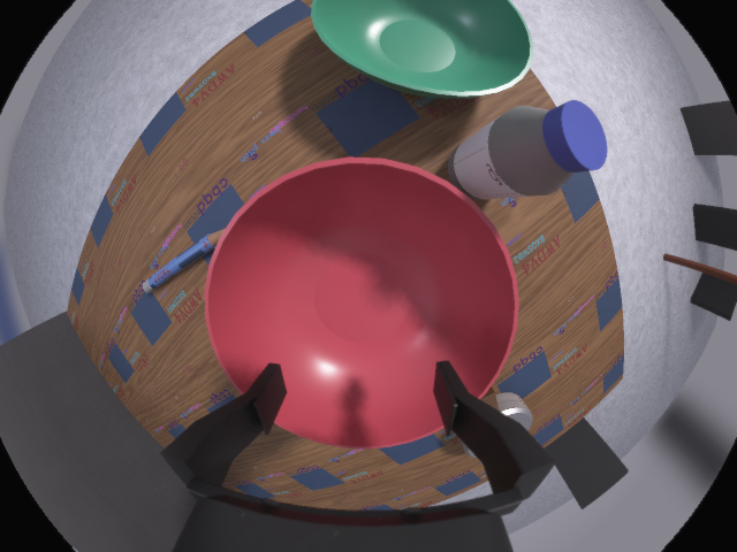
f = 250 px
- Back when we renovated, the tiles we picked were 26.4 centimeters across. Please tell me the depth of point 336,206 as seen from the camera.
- About 15.7 centimeters.
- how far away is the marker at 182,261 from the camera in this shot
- About 18 centimeters.
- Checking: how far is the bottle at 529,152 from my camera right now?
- Its depth is about 8.5 centimeters.
